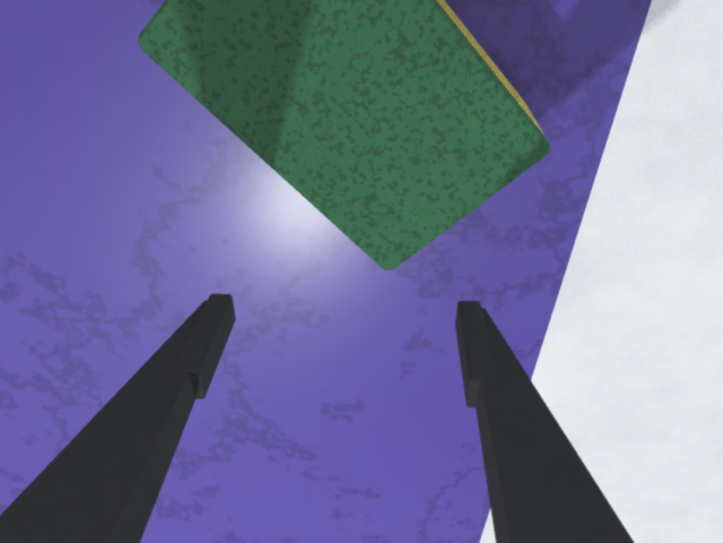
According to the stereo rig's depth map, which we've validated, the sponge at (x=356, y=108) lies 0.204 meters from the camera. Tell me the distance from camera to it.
The answer is 0.204 meters.
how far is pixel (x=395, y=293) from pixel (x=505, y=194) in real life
Straight line: 0.083 meters.
